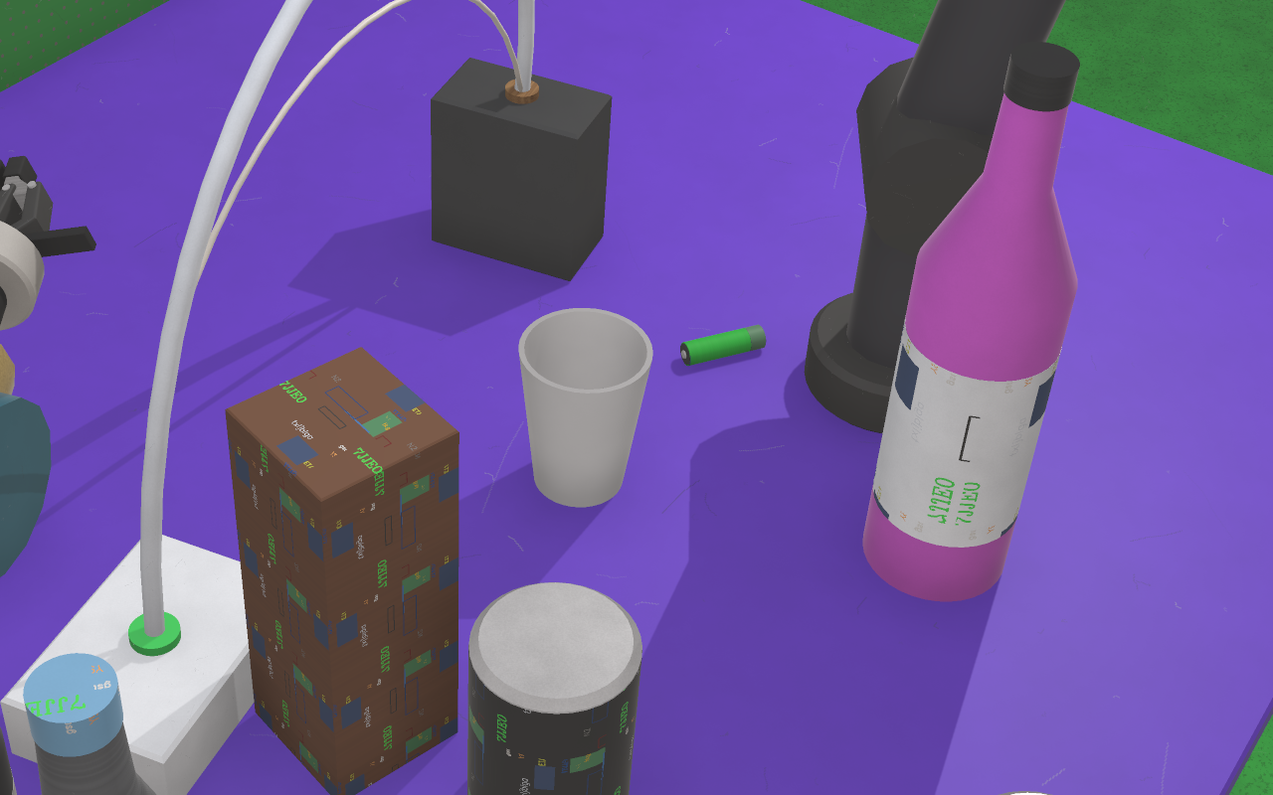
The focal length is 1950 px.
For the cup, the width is 6.1 centimeters.
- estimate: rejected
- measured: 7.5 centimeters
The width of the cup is 7.5 centimeters.
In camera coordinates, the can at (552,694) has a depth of 99.3 centimeters.
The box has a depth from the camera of 98.7 centimeters.
